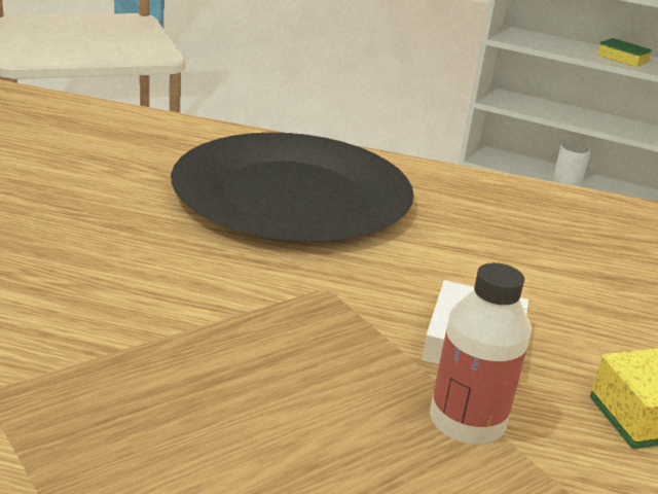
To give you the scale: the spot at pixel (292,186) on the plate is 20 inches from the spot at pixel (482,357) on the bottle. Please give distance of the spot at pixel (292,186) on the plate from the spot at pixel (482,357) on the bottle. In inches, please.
20

